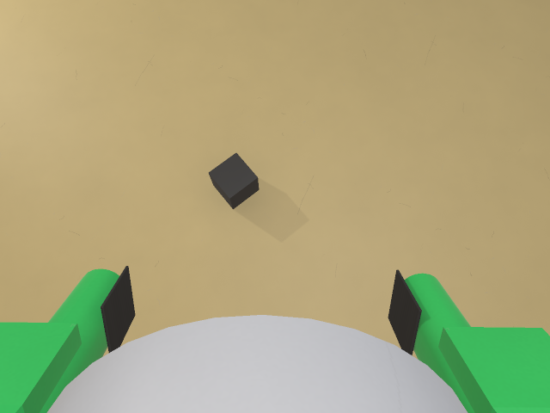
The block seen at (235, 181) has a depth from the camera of 35.4 cm.
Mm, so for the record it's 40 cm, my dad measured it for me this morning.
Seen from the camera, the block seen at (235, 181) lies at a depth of 40 cm.
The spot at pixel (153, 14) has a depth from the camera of 51.2 cm.
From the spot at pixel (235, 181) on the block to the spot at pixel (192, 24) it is 24.6 cm.
